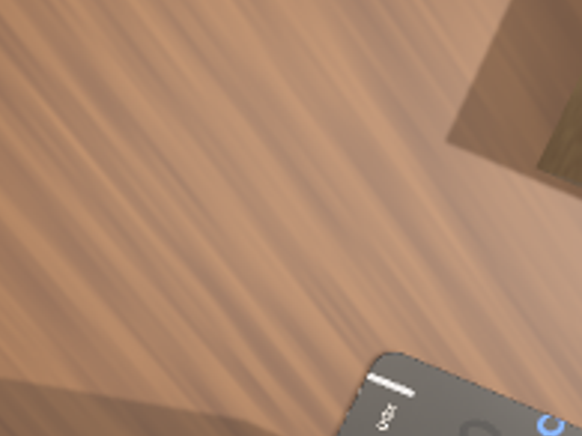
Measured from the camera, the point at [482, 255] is 5.1in away.
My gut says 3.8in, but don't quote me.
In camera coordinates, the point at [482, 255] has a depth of 5.1in.
